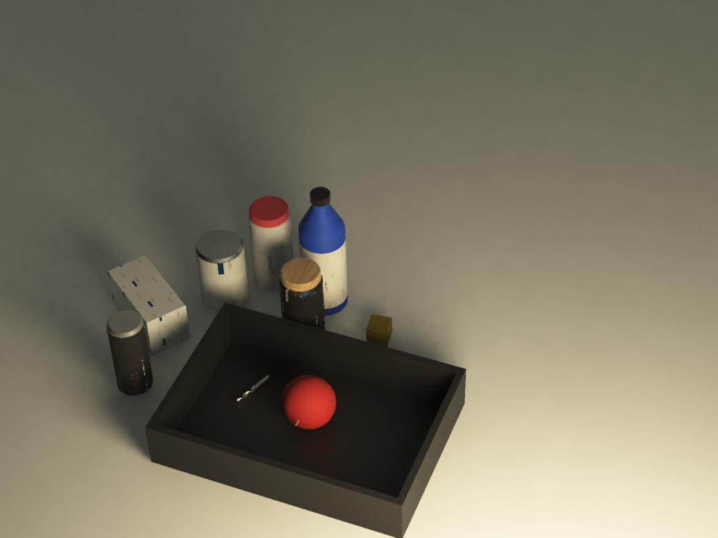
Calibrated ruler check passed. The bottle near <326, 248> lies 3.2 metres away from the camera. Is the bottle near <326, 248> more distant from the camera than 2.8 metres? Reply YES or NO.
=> YES
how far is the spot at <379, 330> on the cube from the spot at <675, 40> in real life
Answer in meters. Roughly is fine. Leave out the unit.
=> 1.3
